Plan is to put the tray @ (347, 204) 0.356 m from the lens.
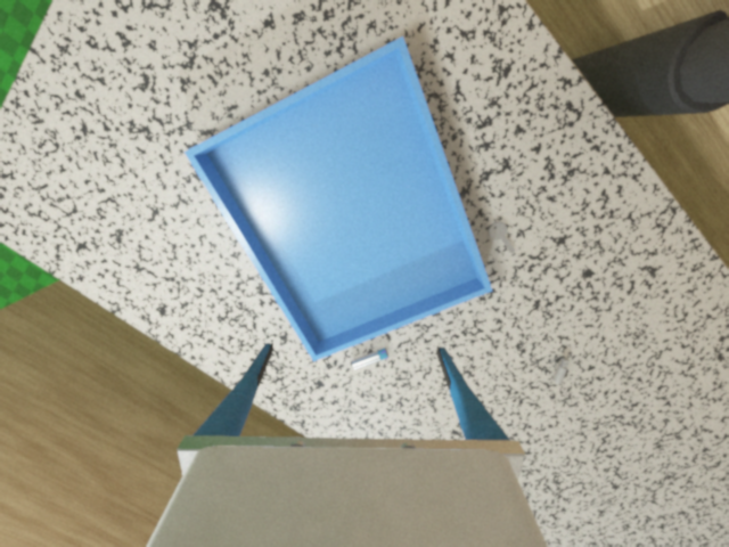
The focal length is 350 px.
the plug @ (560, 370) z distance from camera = 0.49 m
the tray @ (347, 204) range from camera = 0.407 m
